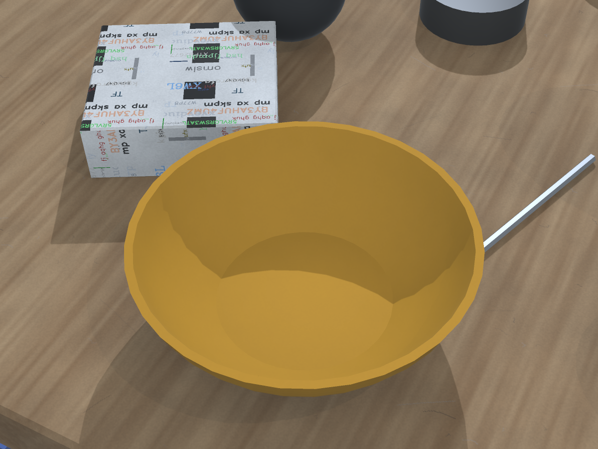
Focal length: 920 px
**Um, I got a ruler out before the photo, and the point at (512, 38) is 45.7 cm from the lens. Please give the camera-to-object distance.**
45.7 cm

